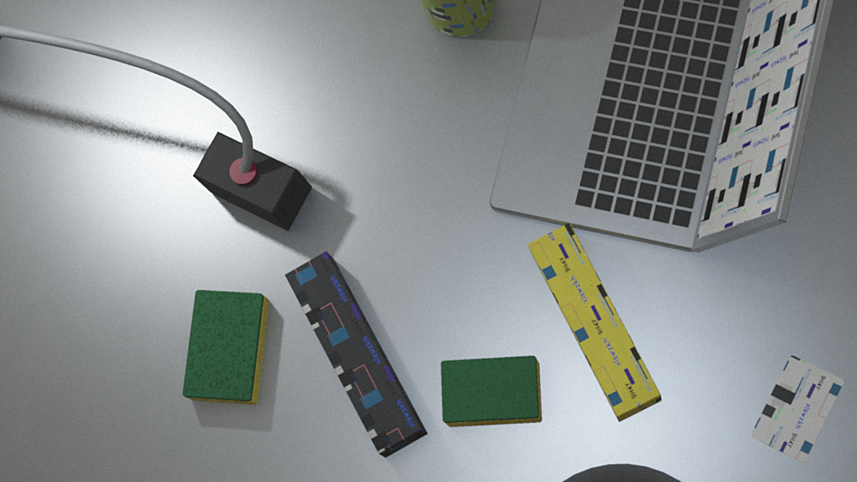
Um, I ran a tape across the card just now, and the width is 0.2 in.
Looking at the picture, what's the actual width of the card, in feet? I think there's been a mix-up: it looks like 0.2 feet, not 0.2 in.
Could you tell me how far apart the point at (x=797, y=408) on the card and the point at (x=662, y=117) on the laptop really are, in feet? Approx. 1 foot.
